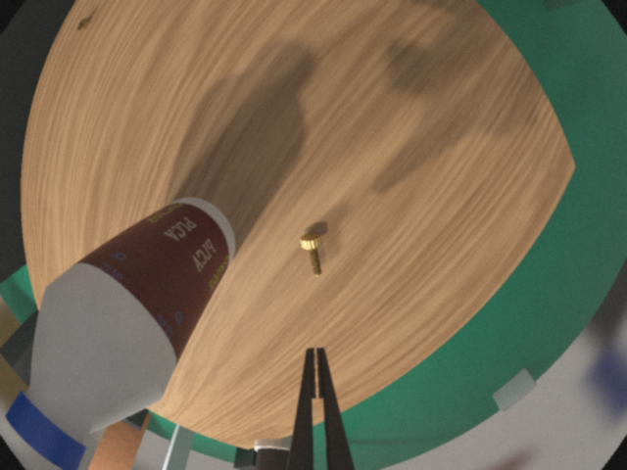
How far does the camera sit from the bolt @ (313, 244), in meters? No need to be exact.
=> The depth at the bolt @ (313, 244) is 0.15 meters.
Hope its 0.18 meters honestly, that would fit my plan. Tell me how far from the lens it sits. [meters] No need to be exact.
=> Relative to the camera, the bolt @ (313, 244) sits at a depth of 0.15 meters.
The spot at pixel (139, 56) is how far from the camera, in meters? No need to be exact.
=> Measured from the camera, the spot at pixel (139, 56) is 0.1 meters away.
